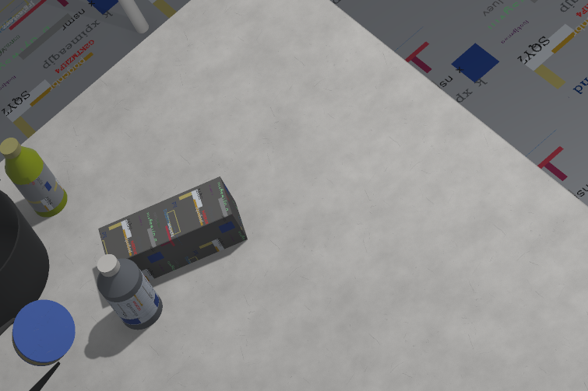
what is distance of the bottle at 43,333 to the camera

The camera is 7.9 feet from the bottle at 43,333.

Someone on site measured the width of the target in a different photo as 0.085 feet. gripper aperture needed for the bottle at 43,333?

0.3 feet, roughly.

